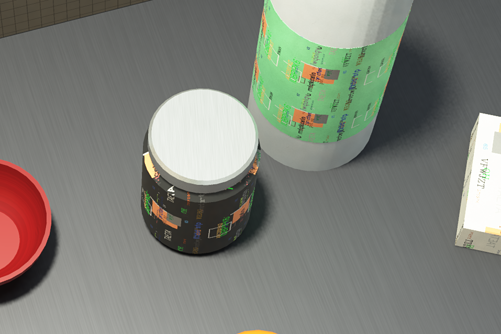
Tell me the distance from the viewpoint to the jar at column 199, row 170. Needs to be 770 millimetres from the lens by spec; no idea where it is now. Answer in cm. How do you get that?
Actual span ≈ 7.1 cm
Edge pixels: (142, 168), (257, 173)
Span in pixels = √((257 - 142)² + (173 - 168)²) = 115 px
Focal length ≈ 1500 px
Depth = focal length · actual span / span in pixels = 1500 · 7.1 / 115 = 92.6 cm
